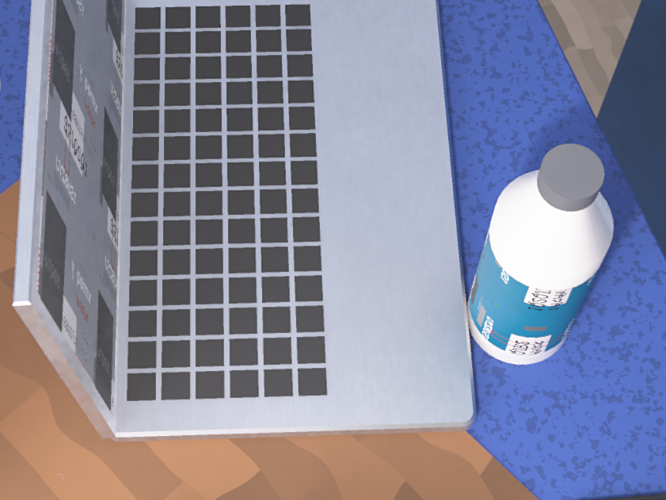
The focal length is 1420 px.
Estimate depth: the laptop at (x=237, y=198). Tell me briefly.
It's about 84.1 cm away.
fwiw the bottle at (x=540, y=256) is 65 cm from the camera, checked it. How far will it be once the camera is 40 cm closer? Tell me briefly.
It works out to 25 cm.
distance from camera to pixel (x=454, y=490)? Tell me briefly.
72.4 cm from the camera.
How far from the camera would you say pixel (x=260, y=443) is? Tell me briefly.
73.2 cm.
